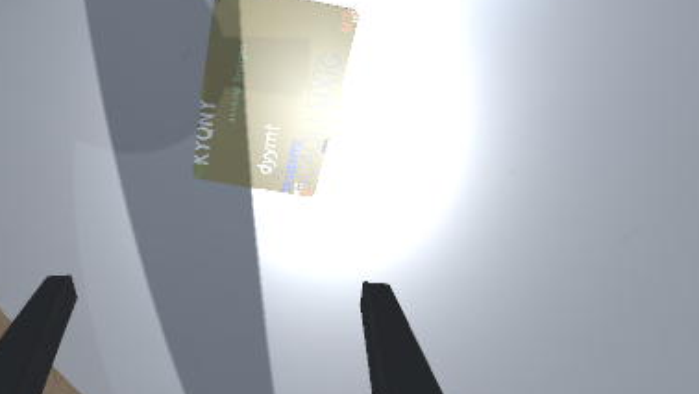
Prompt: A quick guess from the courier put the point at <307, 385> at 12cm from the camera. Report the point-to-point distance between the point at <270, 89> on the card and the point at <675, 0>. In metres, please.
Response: Around 0.176 m

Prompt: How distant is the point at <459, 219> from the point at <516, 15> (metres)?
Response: Around 0.098 m

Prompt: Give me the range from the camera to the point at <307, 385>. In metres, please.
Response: Around 0.333 m

